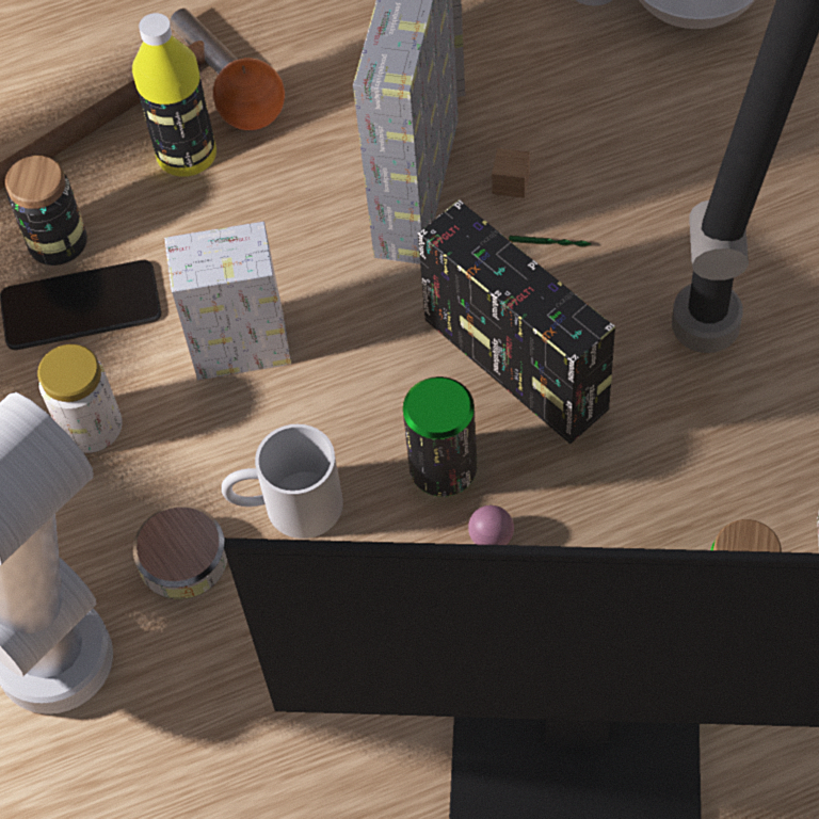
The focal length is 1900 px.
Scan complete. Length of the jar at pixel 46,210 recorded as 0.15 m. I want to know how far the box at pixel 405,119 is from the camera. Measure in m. approximately 2.23 m
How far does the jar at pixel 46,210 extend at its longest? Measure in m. 0.15 m
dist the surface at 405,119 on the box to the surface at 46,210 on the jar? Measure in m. approximately 0.5 m
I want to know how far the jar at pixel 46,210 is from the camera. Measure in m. approximately 2.39 m
